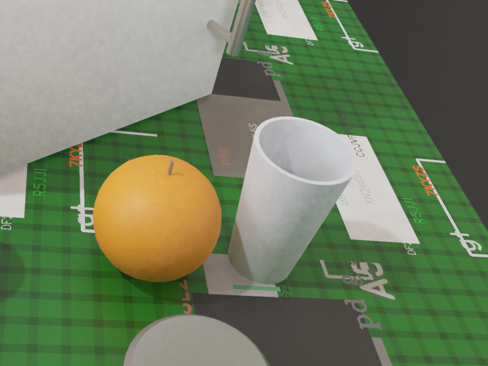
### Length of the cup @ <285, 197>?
0.113 meters

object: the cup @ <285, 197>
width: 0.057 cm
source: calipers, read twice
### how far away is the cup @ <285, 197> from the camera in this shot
0.425 meters

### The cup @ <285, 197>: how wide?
About 0.057 meters, going by the photo. Is 0.057 cm a typo?

